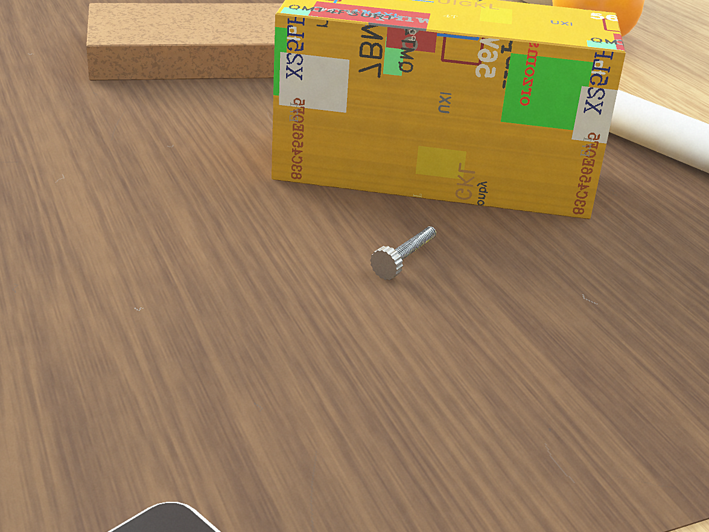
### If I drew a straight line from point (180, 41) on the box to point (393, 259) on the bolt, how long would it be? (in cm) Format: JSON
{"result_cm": 26}

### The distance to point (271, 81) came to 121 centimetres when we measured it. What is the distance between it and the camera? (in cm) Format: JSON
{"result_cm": 121}

